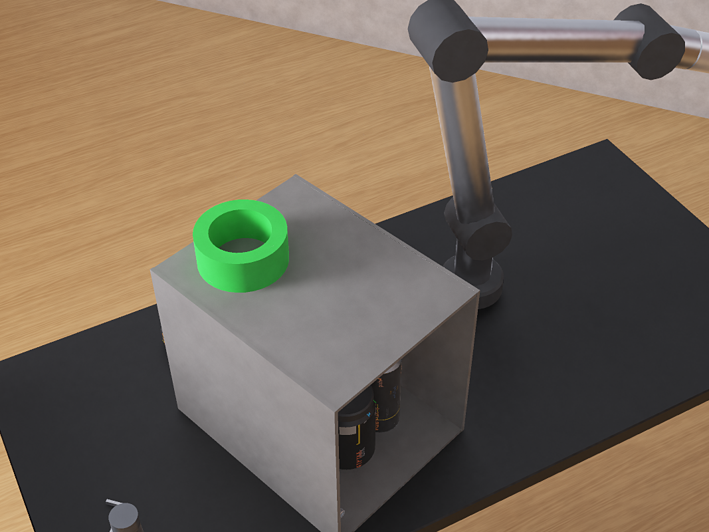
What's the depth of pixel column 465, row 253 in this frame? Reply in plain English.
Looks like 1.54 metres.
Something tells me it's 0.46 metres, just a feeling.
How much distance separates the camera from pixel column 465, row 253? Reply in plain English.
Close to 1.54 metres.
